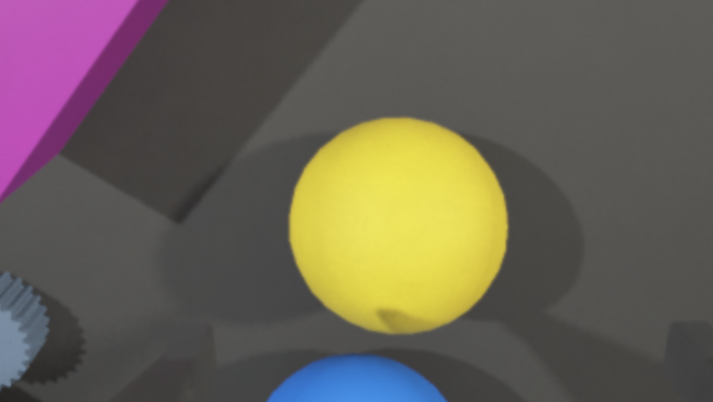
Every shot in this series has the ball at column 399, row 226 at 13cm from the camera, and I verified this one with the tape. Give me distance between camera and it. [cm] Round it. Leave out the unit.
13
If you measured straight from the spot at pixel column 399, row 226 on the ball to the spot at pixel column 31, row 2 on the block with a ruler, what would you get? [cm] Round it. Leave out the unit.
8
